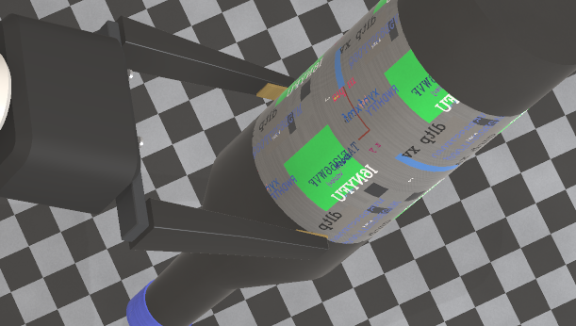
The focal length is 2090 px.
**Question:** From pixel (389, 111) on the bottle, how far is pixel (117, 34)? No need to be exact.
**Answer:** 13 cm

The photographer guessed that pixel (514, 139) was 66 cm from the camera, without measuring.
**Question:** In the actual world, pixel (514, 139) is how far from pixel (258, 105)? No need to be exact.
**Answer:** 14 cm

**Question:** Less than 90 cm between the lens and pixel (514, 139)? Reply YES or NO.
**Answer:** NO

